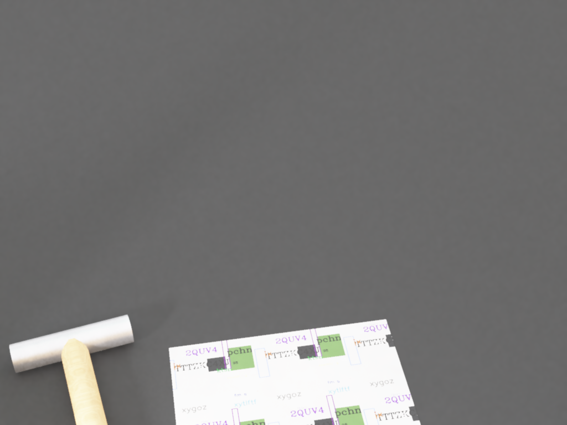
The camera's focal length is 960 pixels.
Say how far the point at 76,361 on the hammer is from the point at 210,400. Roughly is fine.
13 cm.

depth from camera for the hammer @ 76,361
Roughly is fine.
86 cm.

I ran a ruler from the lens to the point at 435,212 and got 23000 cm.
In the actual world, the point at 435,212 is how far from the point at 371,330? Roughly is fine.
19 cm.

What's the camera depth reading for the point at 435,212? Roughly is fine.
Roughly 104 cm. The 23000 cm figure must have the wrong number or unit.

